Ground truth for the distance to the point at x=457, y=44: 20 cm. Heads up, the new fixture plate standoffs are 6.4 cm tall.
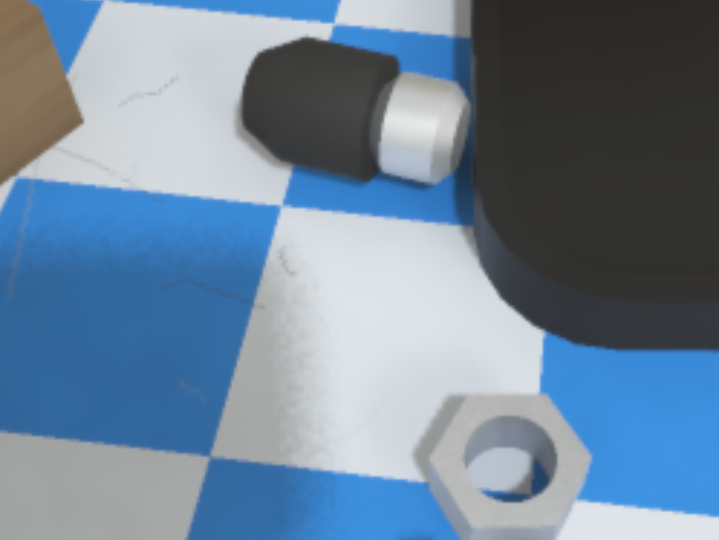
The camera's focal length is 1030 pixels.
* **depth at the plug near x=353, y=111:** 16.5 cm
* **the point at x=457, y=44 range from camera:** 20 cm
